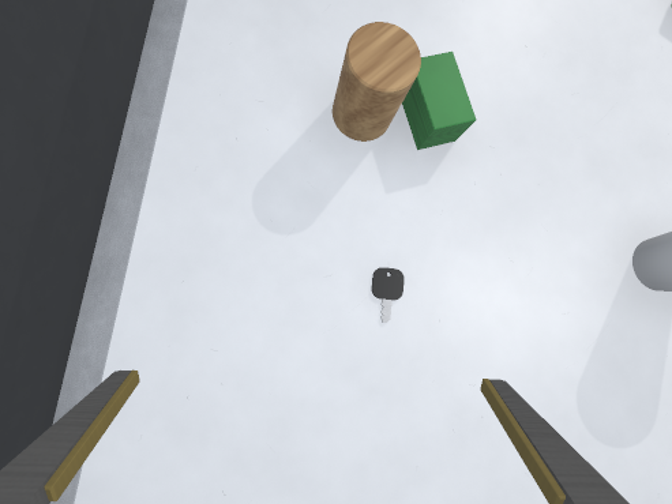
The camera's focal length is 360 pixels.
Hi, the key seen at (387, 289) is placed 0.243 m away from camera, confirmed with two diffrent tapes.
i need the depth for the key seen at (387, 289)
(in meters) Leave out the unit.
0.243
